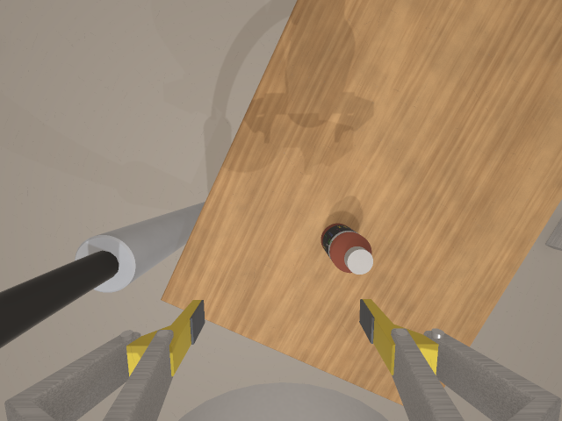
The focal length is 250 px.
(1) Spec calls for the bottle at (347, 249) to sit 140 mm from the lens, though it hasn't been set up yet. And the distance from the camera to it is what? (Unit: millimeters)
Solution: 295 mm
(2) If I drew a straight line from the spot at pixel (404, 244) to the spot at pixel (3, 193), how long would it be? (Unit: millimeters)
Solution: 1576 mm
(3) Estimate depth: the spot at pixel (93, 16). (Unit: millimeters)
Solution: 996 mm
